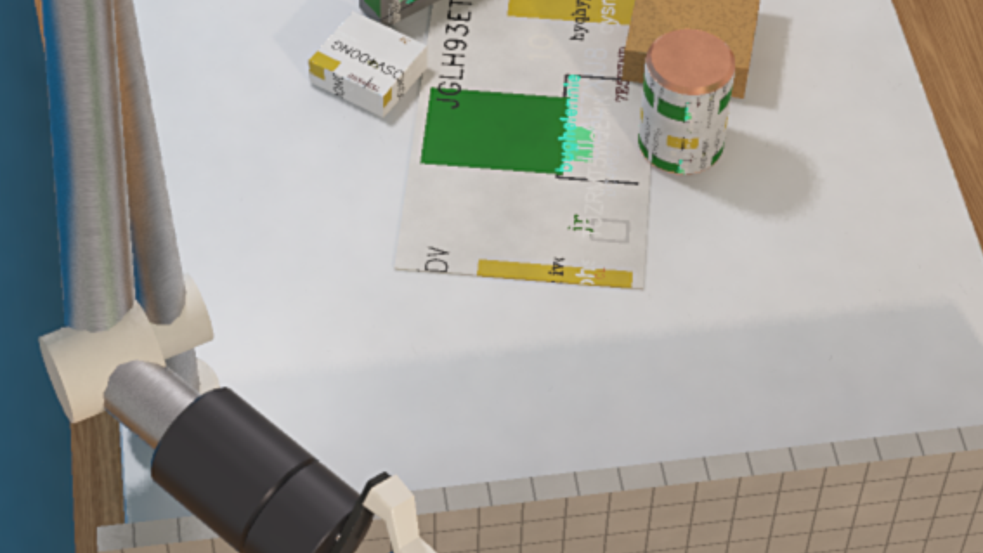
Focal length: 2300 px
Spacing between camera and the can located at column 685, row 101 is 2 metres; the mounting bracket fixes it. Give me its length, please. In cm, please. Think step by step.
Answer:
Distance from the camera ≈ 200.0 cm (your figure)
Edges: (678, 174), (693, 31)
Apparent span = √((693 - 678)² + (174 - 31)²) = 144 px
Real span = distance from the camera · apparent span / focal length = 200.0 · 144 / 2300 = 12.5 cm
